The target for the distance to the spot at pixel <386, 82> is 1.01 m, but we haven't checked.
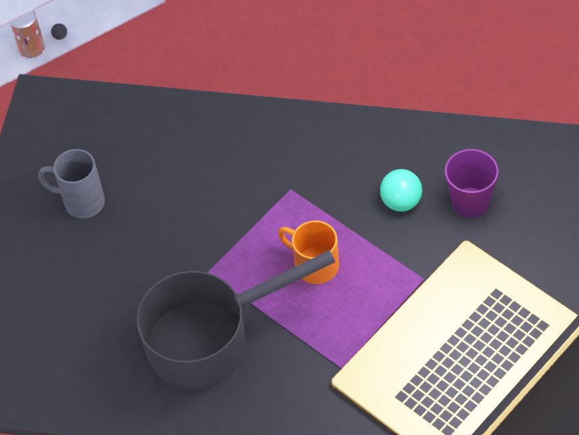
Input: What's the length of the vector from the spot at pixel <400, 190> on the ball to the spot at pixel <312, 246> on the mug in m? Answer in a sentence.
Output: My estimate is 0.18 m.
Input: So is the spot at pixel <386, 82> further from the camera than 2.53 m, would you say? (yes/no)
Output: yes
